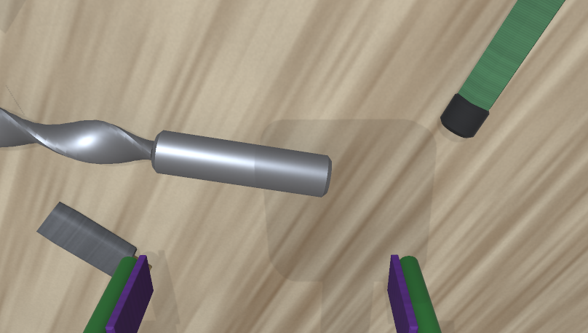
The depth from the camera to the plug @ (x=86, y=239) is 14.2 centimetres.
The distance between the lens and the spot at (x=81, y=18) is 11.7 centimetres.
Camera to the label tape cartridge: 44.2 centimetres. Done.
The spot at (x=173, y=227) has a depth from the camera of 14.7 centimetres.
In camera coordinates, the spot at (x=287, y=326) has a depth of 16.7 centimetres.
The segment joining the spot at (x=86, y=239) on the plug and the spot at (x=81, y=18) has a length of 6.4 centimetres.
